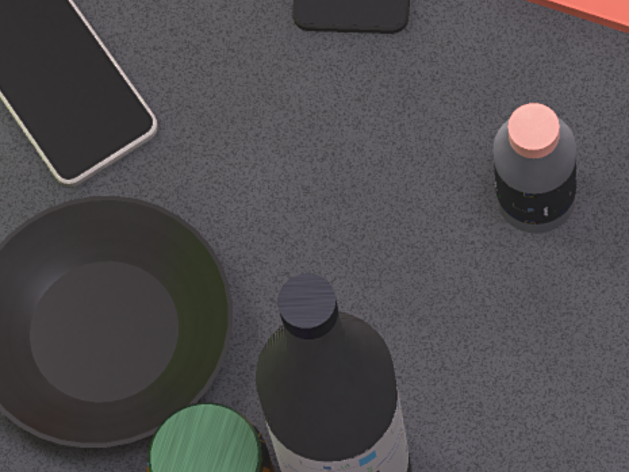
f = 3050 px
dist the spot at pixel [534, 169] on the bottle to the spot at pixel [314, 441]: 0.25 m
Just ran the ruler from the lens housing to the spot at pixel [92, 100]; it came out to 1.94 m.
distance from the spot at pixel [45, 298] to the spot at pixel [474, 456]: 0.29 m
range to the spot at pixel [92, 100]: 1.94 m
